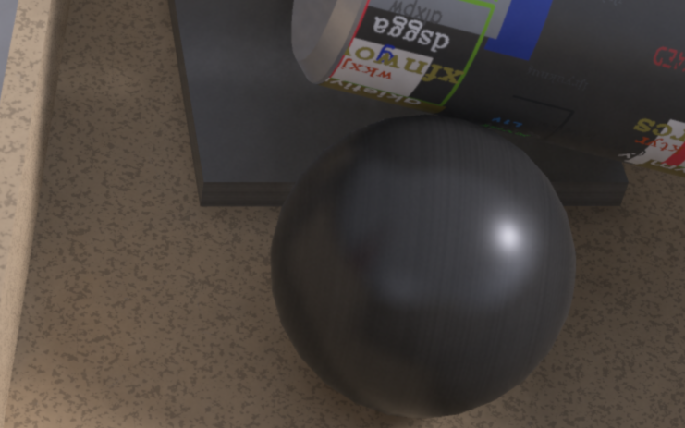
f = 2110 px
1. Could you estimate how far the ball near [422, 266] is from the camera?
43.1 centimeters
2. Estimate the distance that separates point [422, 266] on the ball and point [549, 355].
7.7 centimeters
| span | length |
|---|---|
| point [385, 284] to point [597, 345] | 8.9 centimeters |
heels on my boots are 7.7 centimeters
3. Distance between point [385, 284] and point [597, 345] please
8.9 centimeters
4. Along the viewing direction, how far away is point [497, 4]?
43.6 centimeters
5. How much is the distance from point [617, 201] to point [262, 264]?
9.6 centimeters
